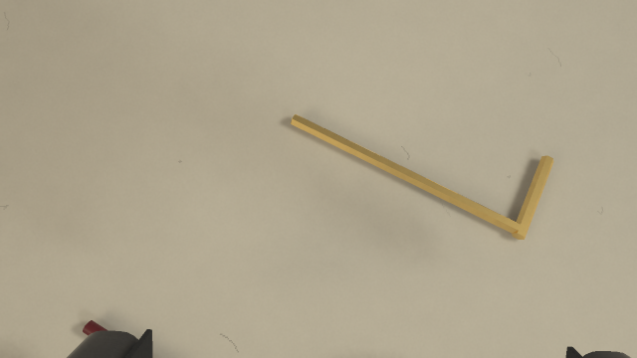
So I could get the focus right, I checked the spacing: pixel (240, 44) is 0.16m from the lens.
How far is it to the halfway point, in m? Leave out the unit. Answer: 0.08
